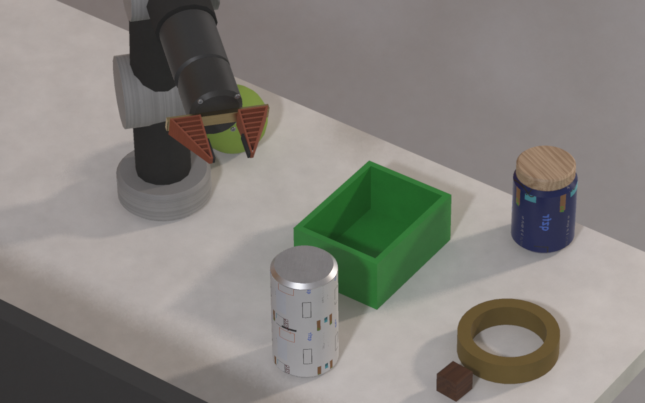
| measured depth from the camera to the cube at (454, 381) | 2.73 metres |
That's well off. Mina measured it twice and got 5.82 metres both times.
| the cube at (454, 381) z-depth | 5.82 metres |
